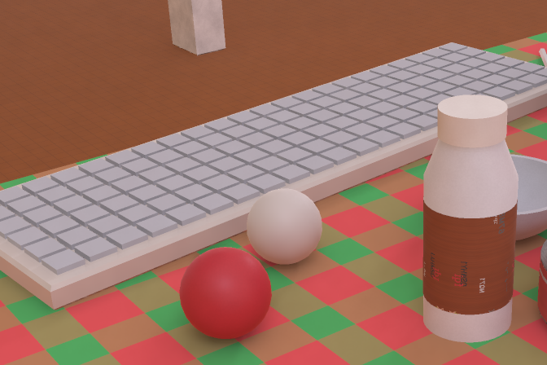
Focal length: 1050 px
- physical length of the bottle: 11 cm
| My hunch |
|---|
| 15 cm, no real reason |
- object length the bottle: 11 cm
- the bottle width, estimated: 4 cm
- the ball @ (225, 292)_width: 4 cm
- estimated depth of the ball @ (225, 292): 47 cm
